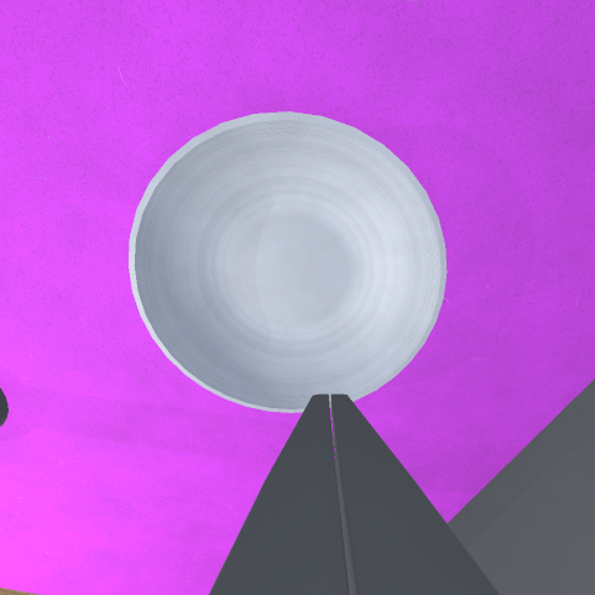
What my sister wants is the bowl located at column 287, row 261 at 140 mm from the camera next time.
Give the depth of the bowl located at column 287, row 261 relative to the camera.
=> 184 mm.
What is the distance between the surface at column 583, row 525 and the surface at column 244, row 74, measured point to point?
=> 641 mm.
